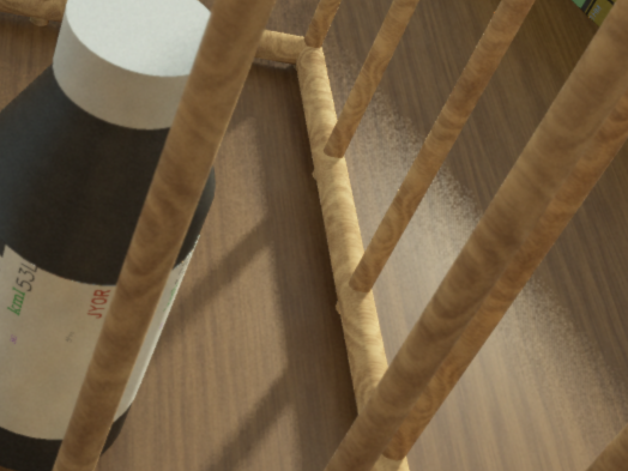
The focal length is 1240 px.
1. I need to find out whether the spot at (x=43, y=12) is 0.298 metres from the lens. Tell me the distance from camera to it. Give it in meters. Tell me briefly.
I'd estimate 0.4 metres.
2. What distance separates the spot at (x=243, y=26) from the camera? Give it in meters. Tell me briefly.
Approximately 0.142 metres.
